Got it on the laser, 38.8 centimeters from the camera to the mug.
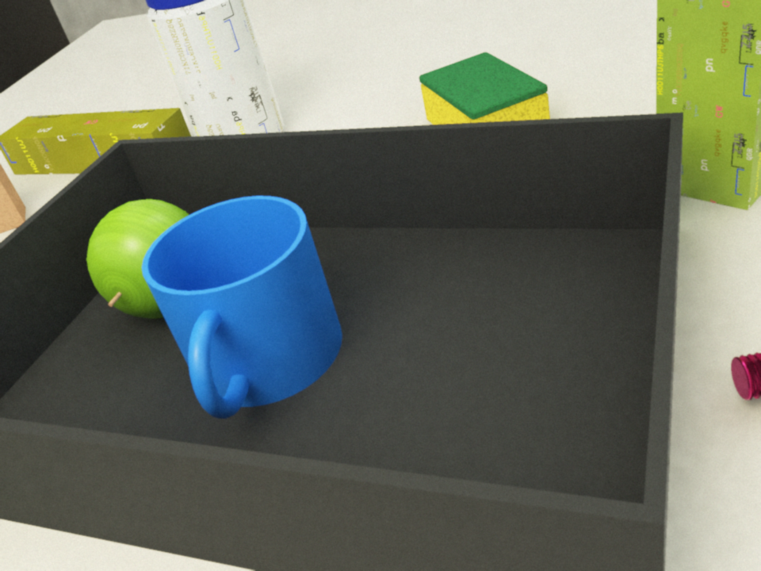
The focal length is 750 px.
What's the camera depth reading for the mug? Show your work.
Depth = 38.8 cm (given)
Answer: 38.8 cm
